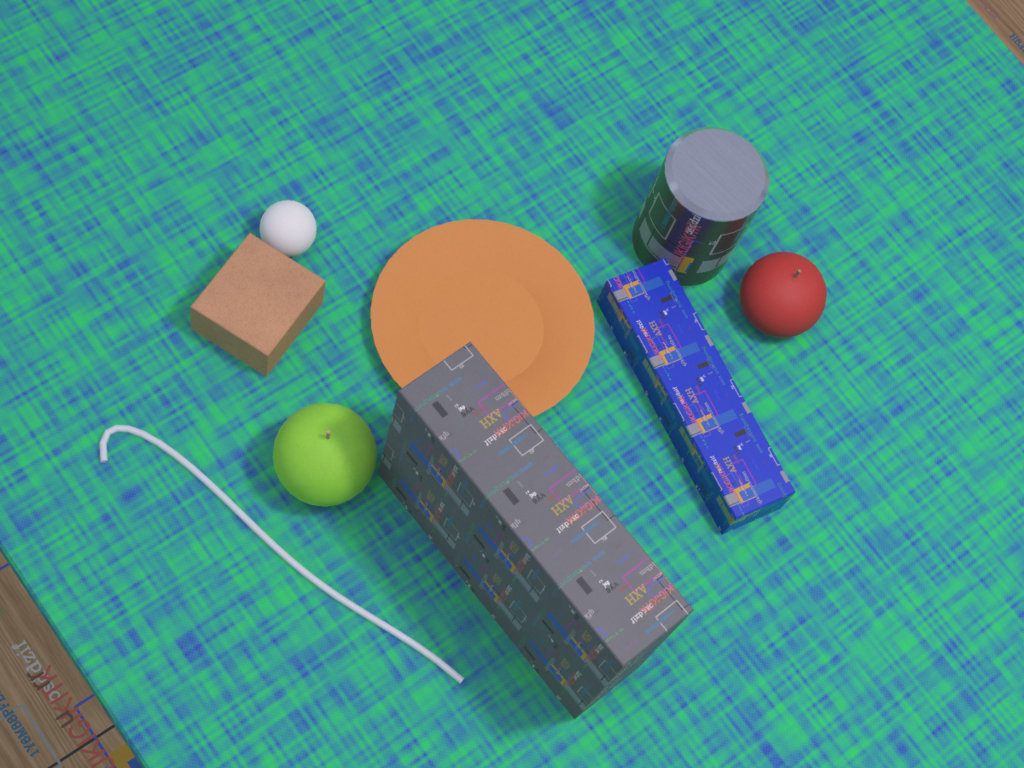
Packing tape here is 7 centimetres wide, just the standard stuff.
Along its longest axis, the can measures 10.4 centimetres.
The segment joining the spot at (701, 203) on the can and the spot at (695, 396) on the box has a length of 13.3 centimetres.
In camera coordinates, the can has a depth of 116.2 centimetres.
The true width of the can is 7.1 centimetres.
